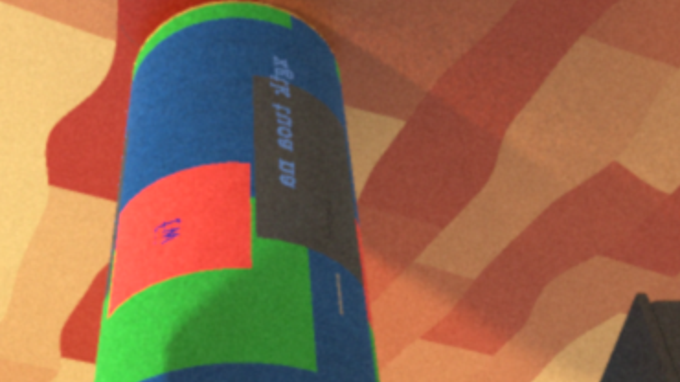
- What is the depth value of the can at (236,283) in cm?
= 15
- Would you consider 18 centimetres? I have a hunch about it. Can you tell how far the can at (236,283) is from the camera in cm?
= 15
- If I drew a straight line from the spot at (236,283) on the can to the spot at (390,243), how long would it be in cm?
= 14
